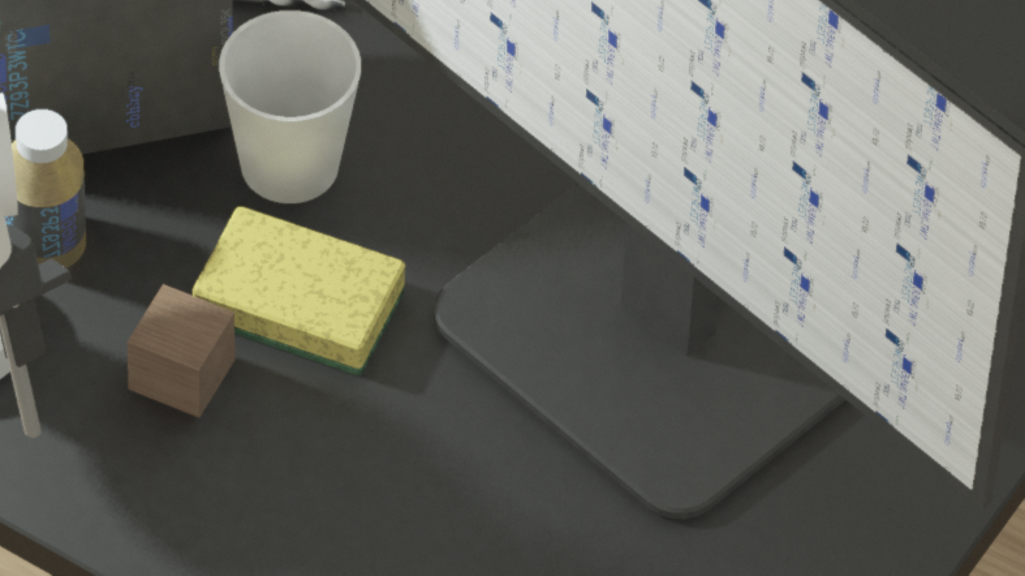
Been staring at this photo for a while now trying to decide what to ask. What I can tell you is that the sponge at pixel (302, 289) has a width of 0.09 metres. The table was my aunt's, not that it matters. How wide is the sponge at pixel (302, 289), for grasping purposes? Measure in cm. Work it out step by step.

Real size = 9.0 cm (your figure)
There's nothing to calculate: the width is 9.0 cm.
